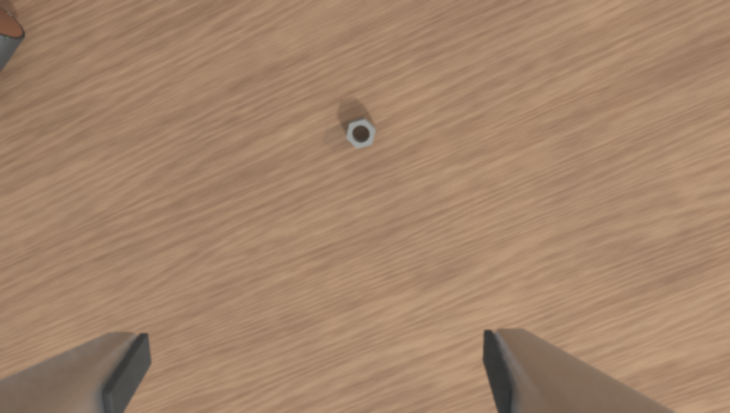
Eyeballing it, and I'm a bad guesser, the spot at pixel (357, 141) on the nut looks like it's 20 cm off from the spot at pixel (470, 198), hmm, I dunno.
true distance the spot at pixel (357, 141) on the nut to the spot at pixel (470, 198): 6 cm.
